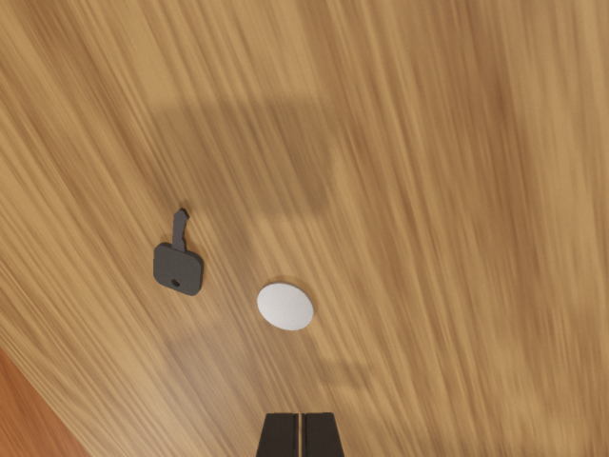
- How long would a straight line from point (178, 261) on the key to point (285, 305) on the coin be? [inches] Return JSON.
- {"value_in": 1.9}
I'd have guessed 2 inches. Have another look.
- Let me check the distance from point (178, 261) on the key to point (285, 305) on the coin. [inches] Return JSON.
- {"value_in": 1.9}
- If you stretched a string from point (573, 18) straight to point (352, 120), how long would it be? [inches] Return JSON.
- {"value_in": 2.3}
